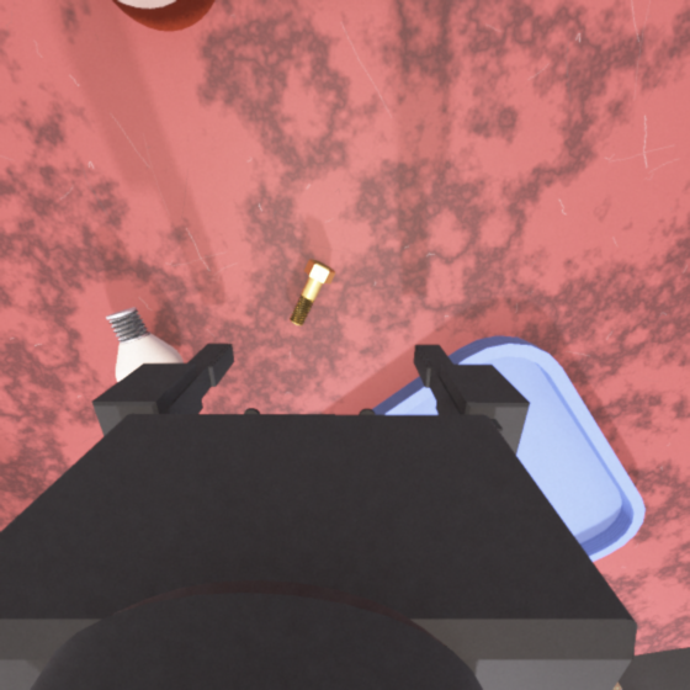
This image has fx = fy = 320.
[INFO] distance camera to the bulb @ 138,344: 15.1cm
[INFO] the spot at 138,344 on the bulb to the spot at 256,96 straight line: 12.2cm
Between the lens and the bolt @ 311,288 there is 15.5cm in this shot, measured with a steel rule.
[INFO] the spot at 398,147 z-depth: 14.3cm
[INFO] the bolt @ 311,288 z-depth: 15.5cm
